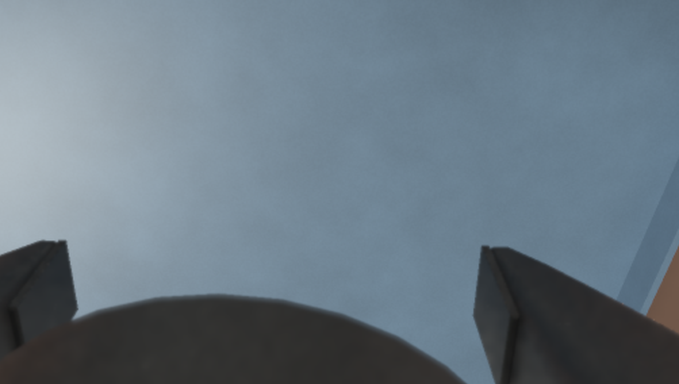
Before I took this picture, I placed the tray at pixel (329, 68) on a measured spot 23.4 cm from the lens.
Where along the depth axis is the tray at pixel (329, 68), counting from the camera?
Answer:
23.4 cm
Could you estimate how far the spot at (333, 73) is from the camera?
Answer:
23.5 cm
